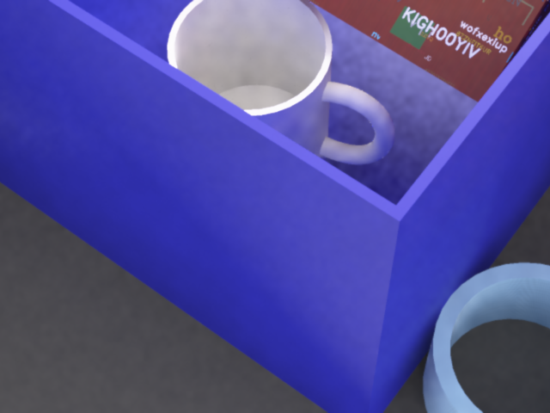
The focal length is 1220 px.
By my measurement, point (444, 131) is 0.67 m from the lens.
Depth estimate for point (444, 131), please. It's 0.67 m away.
